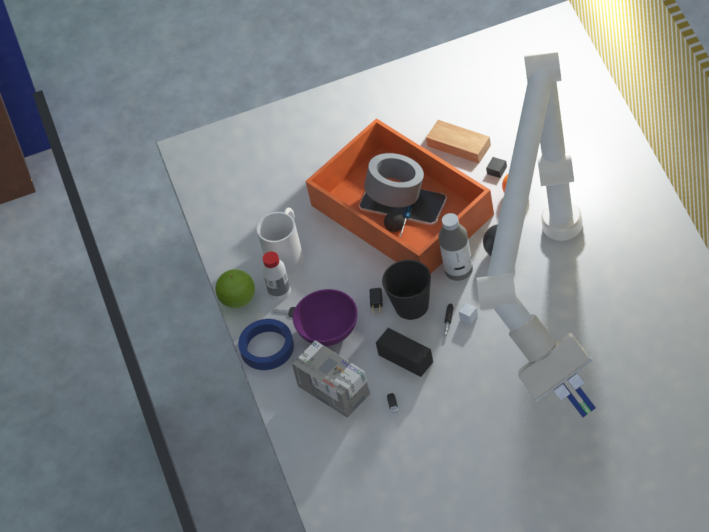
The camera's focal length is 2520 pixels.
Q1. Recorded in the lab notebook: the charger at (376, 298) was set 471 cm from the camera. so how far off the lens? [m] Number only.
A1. 4.71

